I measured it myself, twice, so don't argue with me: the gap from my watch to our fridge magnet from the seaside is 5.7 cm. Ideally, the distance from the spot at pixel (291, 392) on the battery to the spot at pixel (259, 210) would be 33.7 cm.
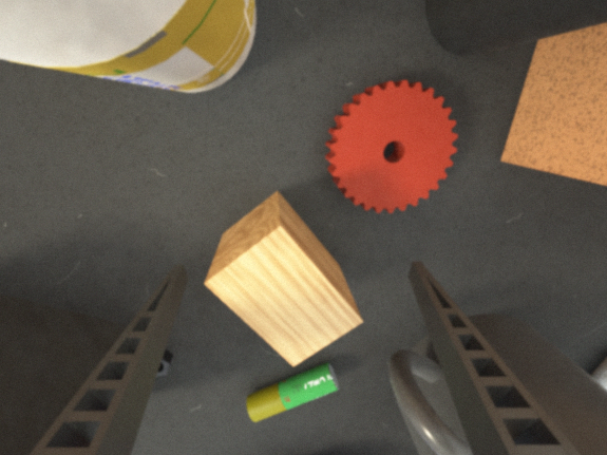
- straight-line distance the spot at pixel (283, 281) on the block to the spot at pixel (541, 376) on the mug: 11.9 cm
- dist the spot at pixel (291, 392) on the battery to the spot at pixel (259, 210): 10.1 cm
